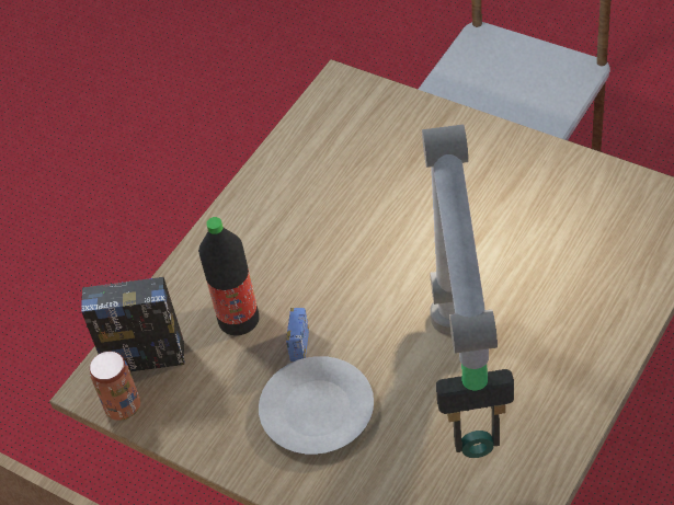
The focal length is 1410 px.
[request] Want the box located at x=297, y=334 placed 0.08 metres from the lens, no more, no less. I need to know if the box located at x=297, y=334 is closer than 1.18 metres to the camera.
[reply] Nope
